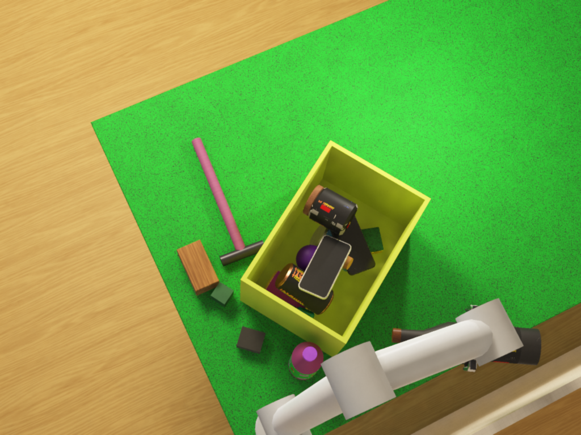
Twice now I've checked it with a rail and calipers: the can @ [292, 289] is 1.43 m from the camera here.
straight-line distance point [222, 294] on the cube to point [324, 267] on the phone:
0.21 m.
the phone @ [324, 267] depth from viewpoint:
1.44 m.
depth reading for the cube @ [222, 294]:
1.51 m.
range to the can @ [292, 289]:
1.43 m.
